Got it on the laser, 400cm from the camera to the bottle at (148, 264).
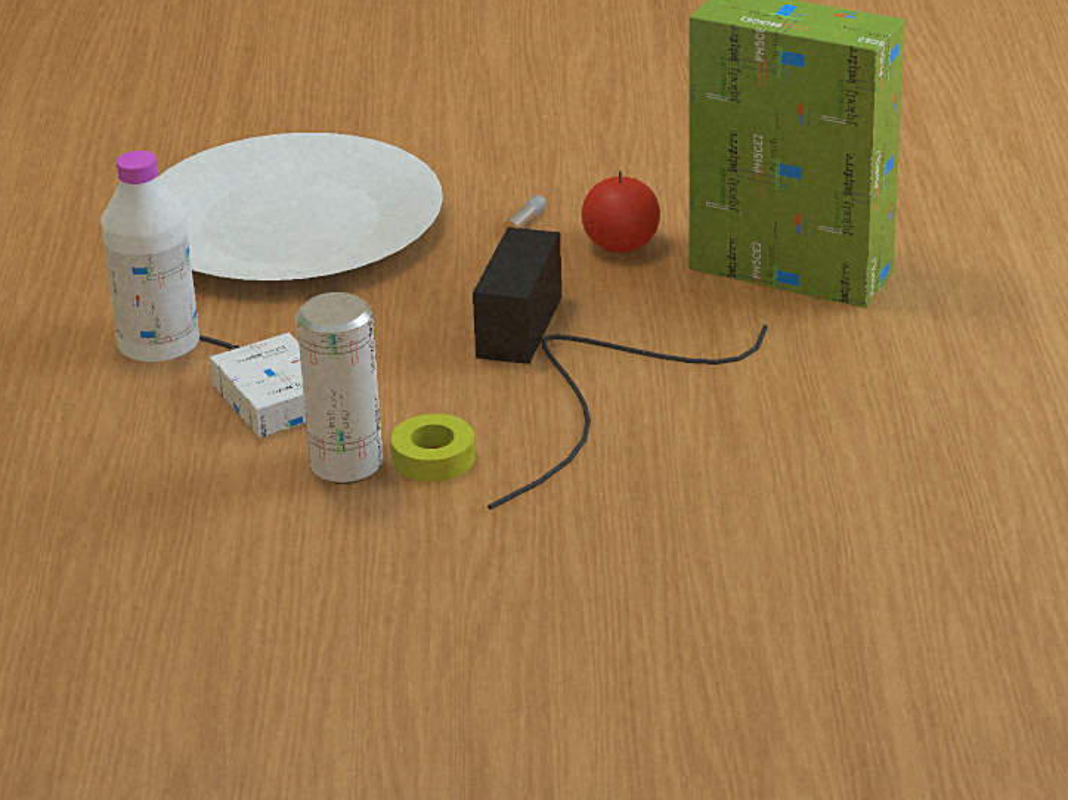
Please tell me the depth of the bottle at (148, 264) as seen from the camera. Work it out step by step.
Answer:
Depth = 400.0 cm (your figure)
Answer: 400.0 cm
